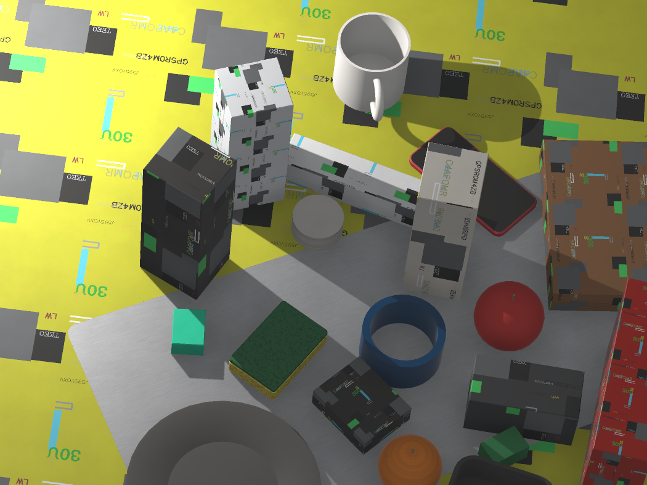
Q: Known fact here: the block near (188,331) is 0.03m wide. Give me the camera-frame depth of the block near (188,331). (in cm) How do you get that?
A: Real span = 3.0 cm (given)
Opposite edges: (172, 331), (204, 332)
Span in pixels = √((204 - 172)² + (332 - 331)²) = 32 px
Focal length ≈ 3160 px
Distance from the camera = focal length × real span / span in pixels = 3160 × 3.0 / 32 = 296.2 cm
